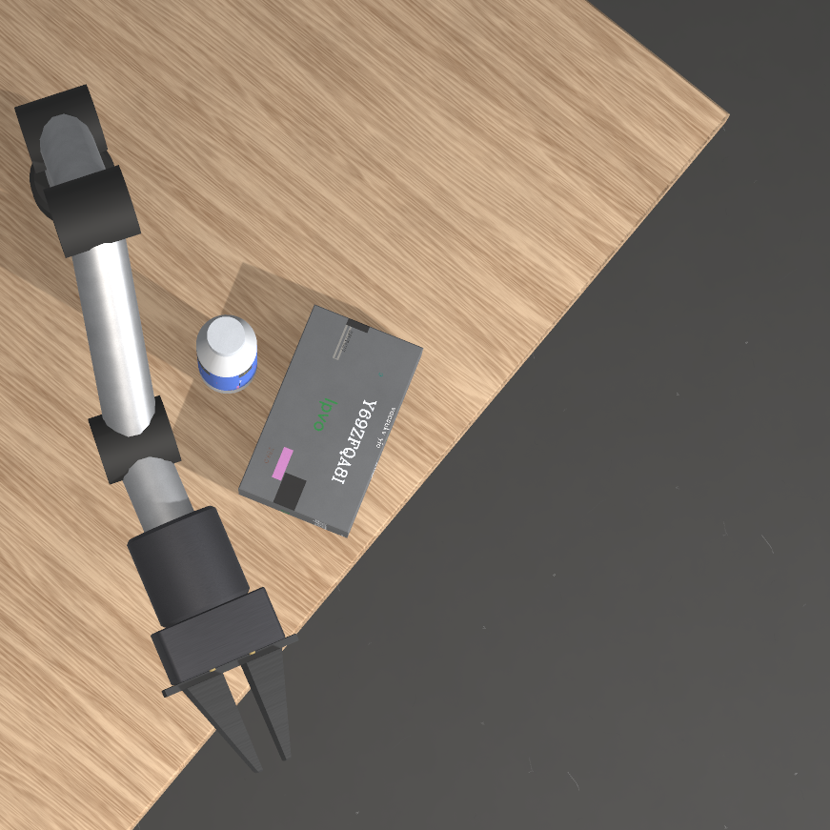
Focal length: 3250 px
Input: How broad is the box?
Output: In reality, the box is 0.1 m wide.
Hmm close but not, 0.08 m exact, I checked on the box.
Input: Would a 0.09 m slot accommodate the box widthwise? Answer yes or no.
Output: yes
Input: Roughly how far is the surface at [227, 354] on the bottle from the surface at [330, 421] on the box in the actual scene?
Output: The direct distance between the surface at [227, 354] on the bottle and the surface at [330, 421] on the box works out to 0.11 m.
